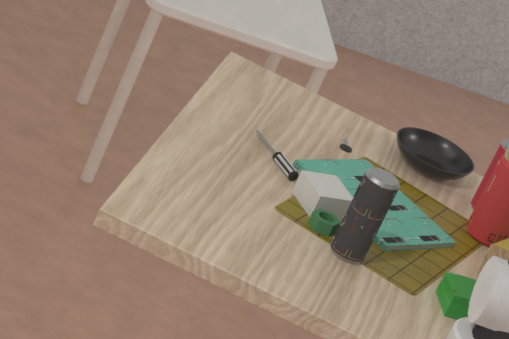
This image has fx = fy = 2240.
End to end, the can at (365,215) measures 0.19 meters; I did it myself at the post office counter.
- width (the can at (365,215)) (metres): 0.07
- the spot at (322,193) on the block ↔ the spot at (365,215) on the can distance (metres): 0.17
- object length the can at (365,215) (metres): 0.19
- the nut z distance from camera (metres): 4.3
